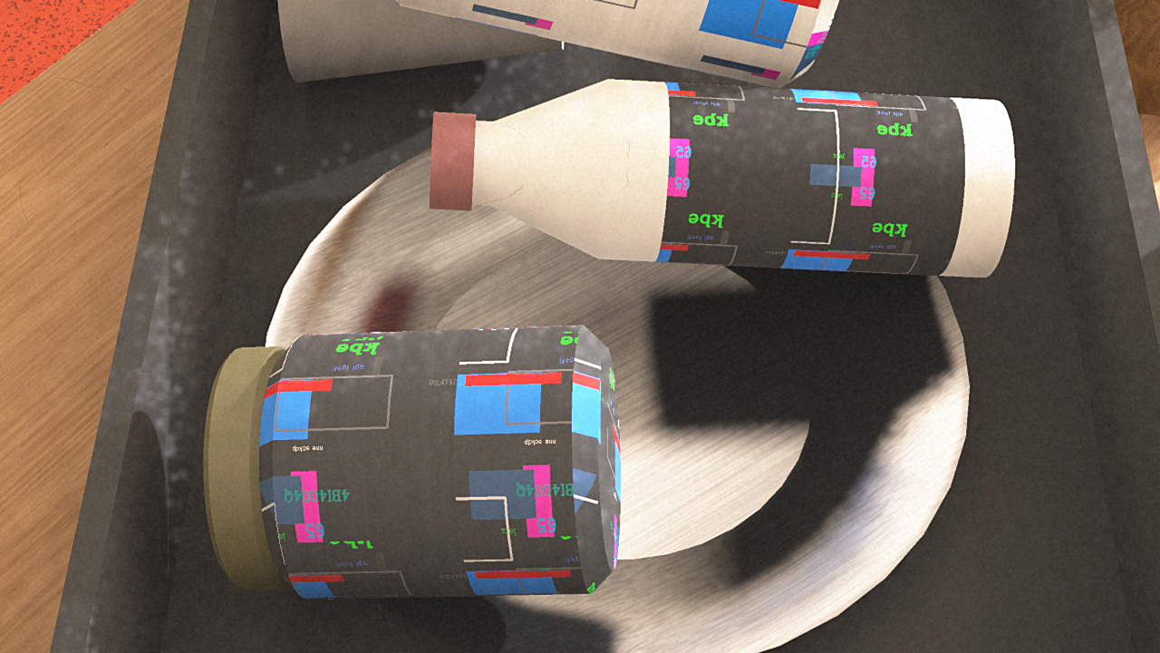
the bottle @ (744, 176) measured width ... 5.5 centimetres
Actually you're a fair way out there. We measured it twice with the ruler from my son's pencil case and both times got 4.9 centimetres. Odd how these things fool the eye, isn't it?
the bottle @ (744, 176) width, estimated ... 4.9 centimetres
